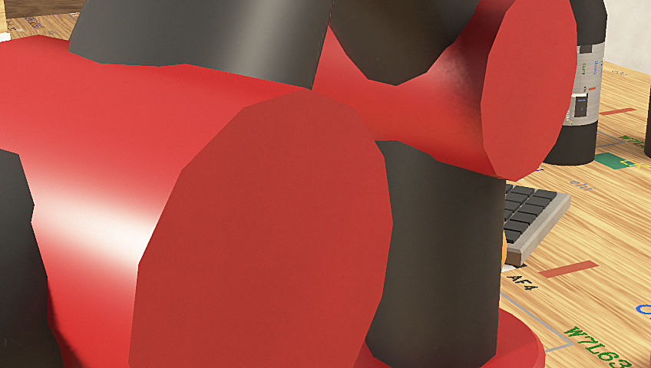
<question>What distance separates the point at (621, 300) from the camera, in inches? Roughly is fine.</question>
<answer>I'd say 26 inches.</answer>
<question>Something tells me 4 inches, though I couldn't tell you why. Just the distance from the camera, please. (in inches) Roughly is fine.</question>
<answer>Somewhere near 26 inches.</answer>
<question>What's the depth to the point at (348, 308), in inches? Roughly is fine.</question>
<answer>About 11 inches from the camera.</answer>
